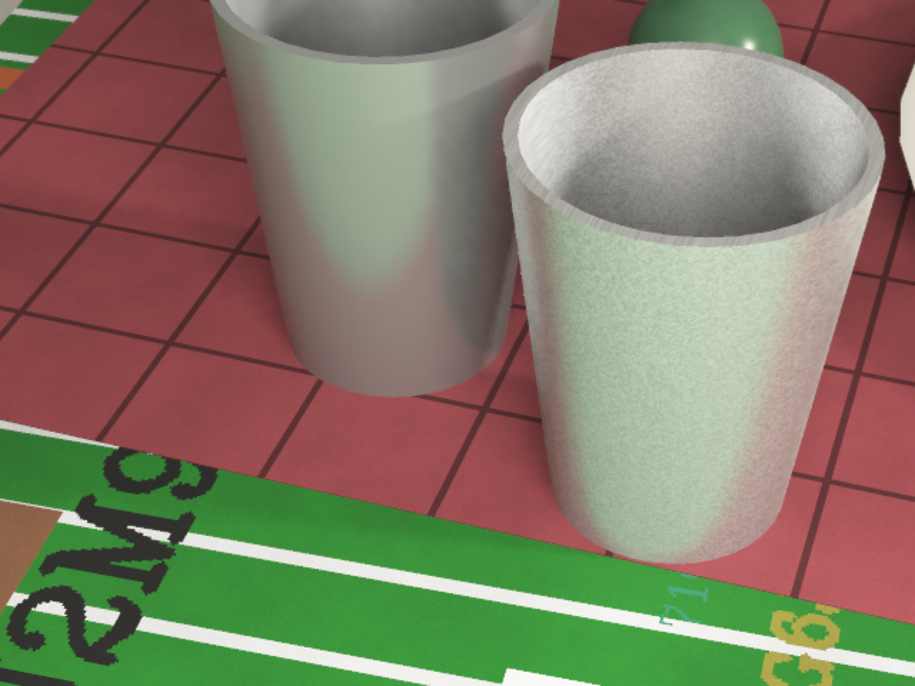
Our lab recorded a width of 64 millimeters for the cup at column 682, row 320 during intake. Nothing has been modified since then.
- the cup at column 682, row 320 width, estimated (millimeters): 64
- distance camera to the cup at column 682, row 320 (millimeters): 366
